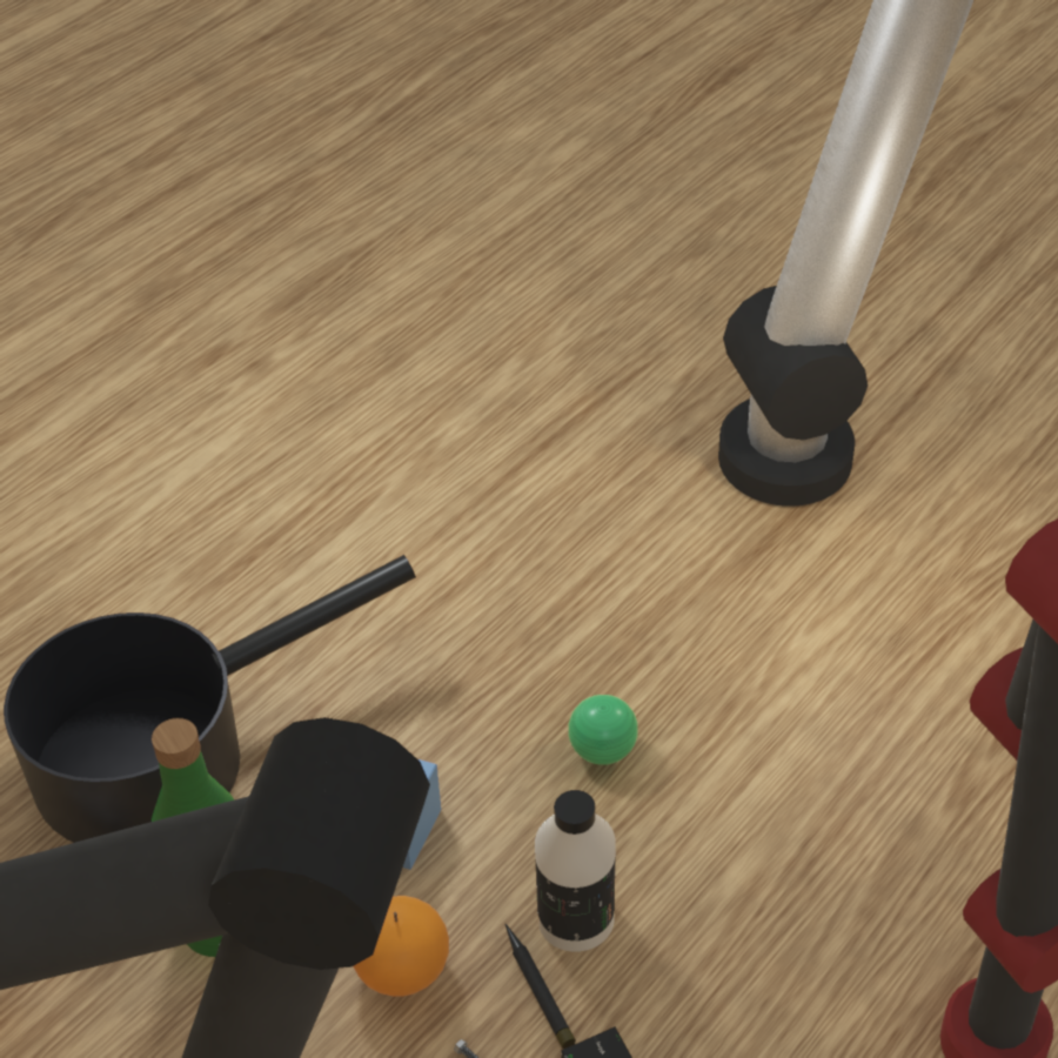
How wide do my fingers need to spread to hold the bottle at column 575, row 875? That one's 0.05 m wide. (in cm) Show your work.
True size = 5.0 cm (your figure)
No estimate is needed, so the answer is 5.0 cm.
